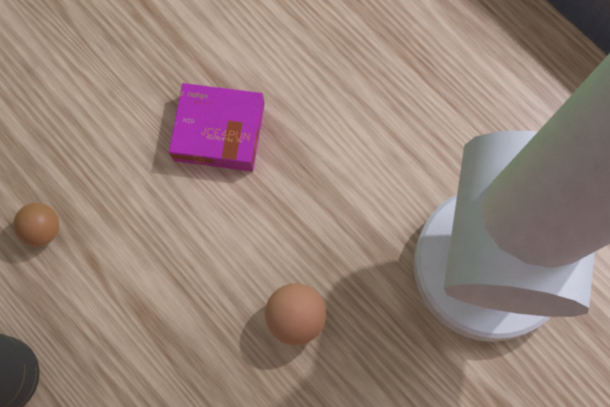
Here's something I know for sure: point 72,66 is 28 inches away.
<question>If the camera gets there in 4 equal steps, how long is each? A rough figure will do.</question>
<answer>7 inches</answer>
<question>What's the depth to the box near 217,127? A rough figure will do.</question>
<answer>about 26 inches</answer>
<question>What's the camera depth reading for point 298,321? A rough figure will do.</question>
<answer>about 24 inches</answer>
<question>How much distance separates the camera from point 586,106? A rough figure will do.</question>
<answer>about 13 inches</answer>
